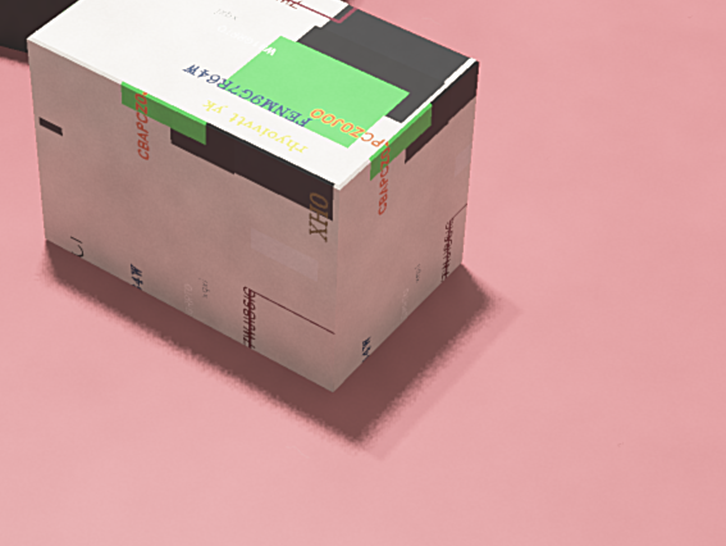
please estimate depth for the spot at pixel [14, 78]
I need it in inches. ~29 inches.
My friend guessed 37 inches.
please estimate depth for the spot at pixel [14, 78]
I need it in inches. ~29 inches.
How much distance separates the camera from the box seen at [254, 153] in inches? ~23 inches.
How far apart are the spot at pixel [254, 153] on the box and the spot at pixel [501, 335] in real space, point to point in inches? ~4 inches.
